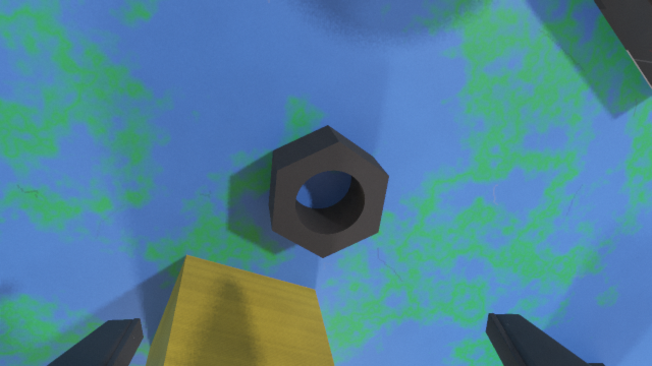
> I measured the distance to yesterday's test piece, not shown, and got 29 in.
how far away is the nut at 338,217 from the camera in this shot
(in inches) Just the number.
6.4
